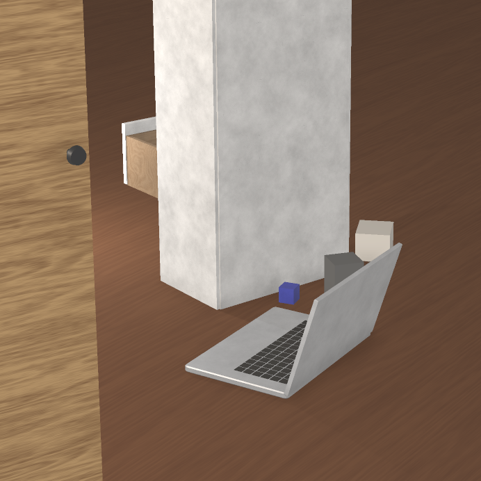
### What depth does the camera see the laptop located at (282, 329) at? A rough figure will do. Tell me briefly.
The laptop located at (282, 329) sits about 2.7 m away.

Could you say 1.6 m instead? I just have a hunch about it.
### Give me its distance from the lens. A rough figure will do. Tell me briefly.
Maybe 2.7 m.

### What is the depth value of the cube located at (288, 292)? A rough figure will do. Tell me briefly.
2.9 m, roughly.

